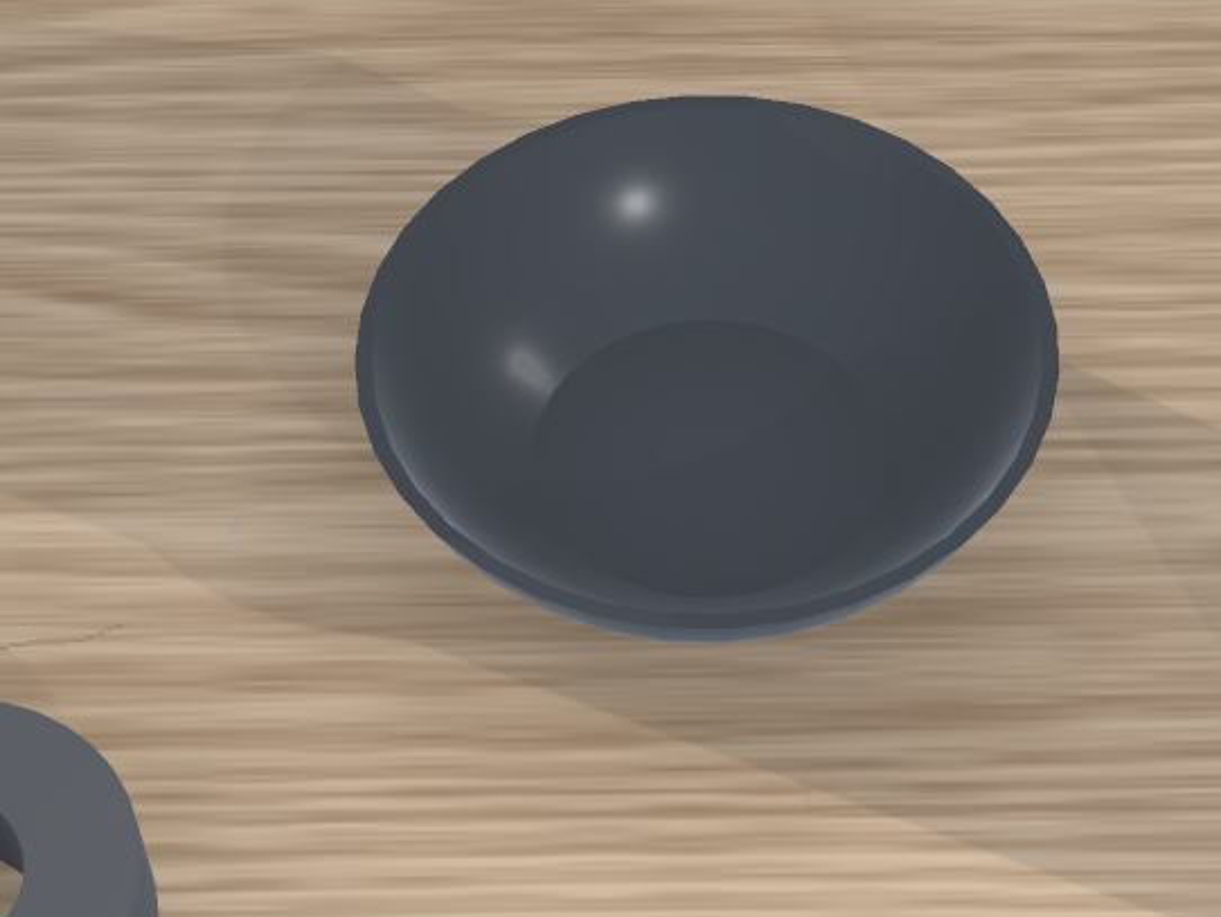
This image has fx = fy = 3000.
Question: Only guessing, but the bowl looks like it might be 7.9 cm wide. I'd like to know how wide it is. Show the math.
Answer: Distance from the camera ≈ 51.6 cm
Edges: (357, 369), (1057, 369)
Size in the image = 1057 − 357 = 700 px
True size = distance from the camera × size in the image / focal length = 51.6 × 700 / 3000 = 12.0 cm
